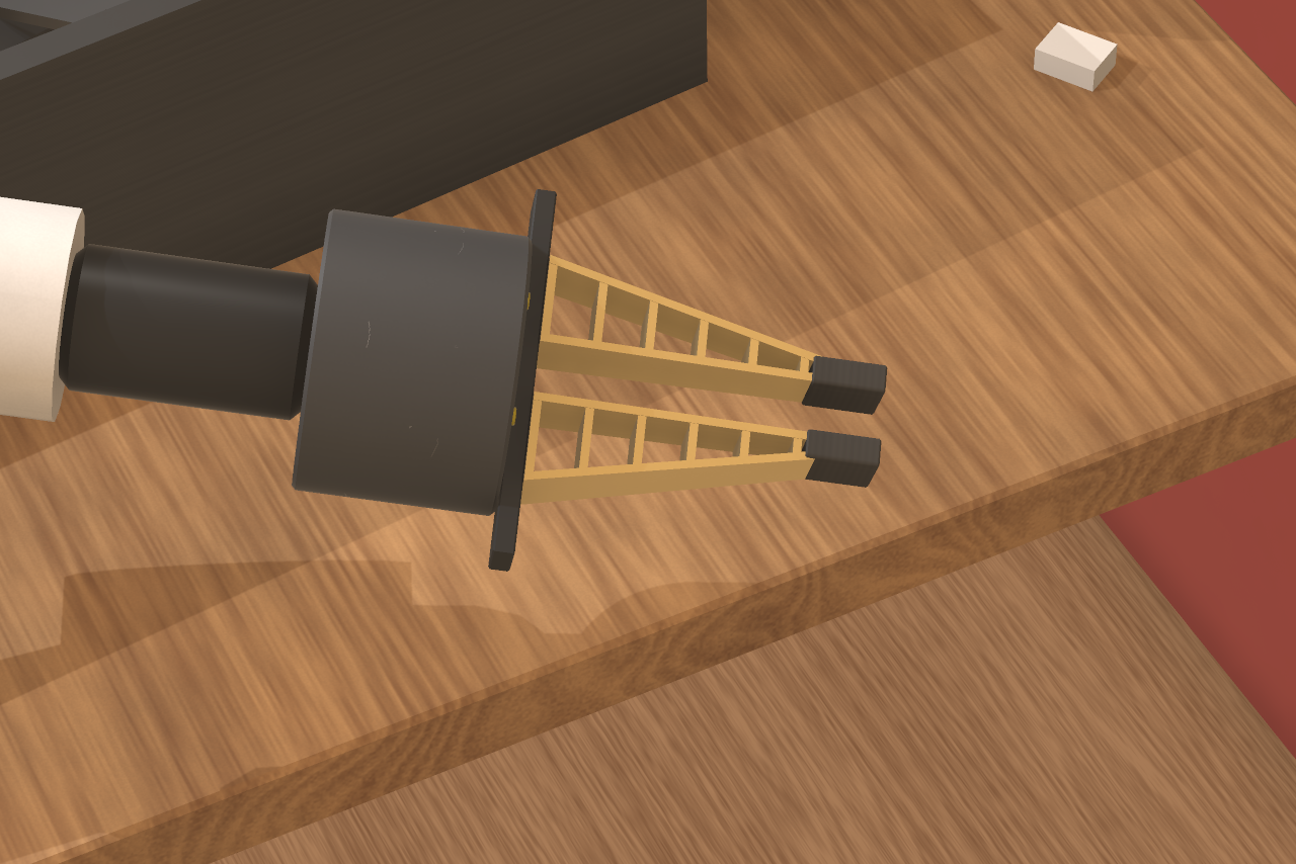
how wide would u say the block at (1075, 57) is Roughly 0.03 m.
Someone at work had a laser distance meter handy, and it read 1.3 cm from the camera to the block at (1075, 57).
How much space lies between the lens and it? It looks closer to 1.28 m, so I'd double-check that 1.3 cm.
